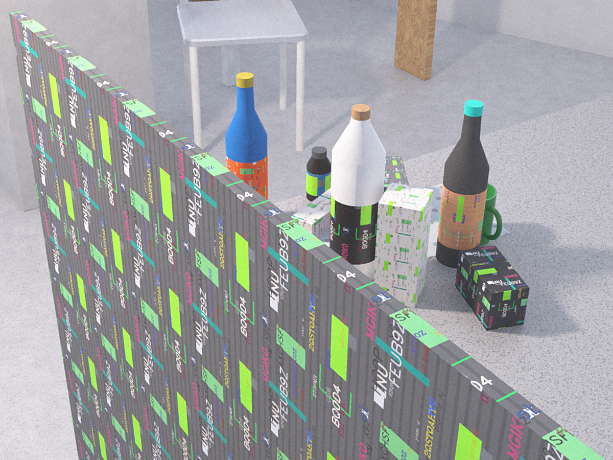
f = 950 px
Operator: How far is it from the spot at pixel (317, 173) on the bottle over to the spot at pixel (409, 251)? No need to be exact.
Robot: about 38 centimeters
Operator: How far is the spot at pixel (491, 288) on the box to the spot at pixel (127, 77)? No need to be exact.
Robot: about 197 centimeters
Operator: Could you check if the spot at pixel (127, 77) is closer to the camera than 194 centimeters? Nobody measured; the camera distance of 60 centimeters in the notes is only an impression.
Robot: nope
